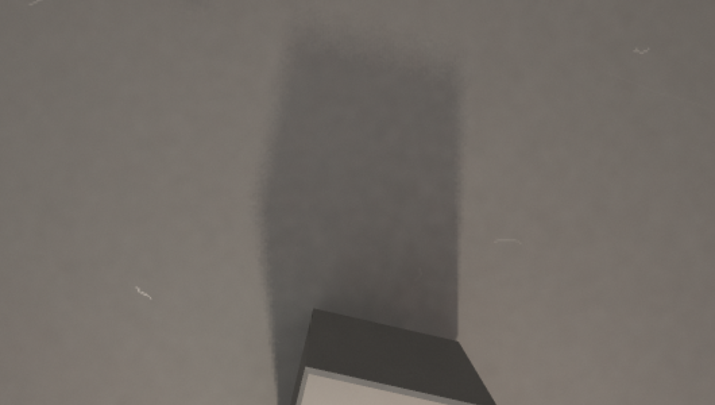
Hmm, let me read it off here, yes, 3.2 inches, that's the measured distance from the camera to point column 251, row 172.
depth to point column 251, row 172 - 3.2 inches
